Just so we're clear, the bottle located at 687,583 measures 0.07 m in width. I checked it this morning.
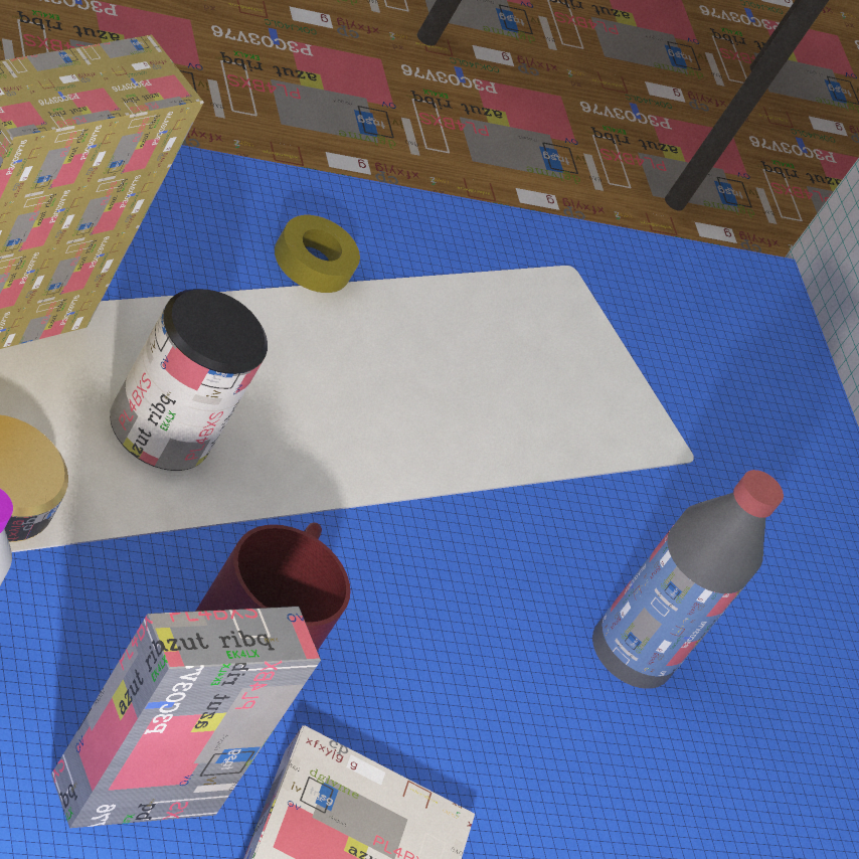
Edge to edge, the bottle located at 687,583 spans 0.07 m.
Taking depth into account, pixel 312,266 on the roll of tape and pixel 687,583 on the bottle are 0.44 m apart.
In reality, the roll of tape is 0.07 m wide.
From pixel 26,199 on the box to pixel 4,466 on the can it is 0.19 m.
